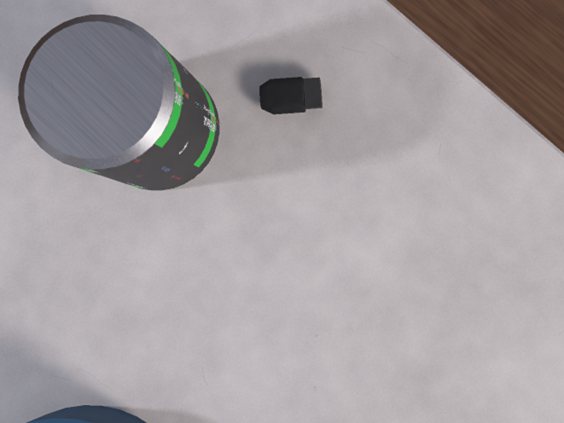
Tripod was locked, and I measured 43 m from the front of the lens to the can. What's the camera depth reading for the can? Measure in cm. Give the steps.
43 m can't be right, so I'll go by the picture.
Physical span ≈ 6.4 cm
Edges: (97, 174), (145, 30)
Span in pixels = √((145 − 97)² + (174 − 30)²) = 152 px
Focal length ≈ 1030 px
Depth = focal length × physical span ÷ span in pixels = 1030 × 6.4 ÷ 152 = 43.4 cm
